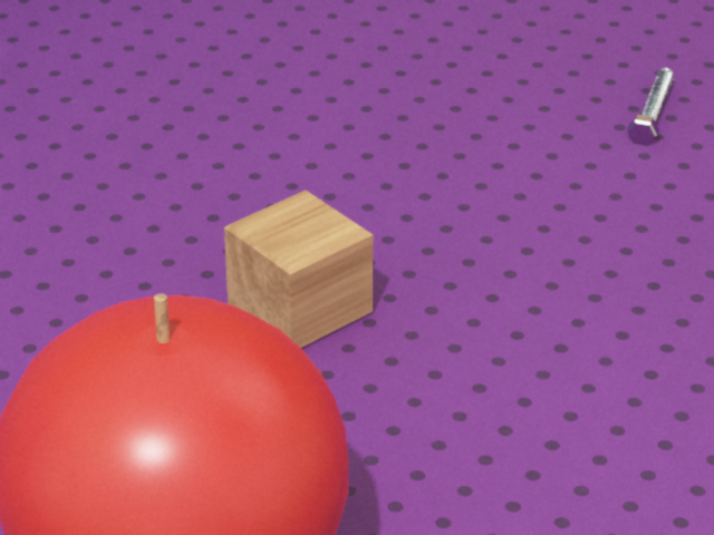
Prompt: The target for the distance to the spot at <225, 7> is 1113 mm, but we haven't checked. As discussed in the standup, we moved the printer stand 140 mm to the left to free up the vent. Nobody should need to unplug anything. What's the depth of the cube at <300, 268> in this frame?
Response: 475 mm

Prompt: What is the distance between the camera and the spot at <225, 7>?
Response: 638 mm

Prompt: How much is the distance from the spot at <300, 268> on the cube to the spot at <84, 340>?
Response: 97 mm

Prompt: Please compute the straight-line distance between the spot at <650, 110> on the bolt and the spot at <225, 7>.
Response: 149 mm

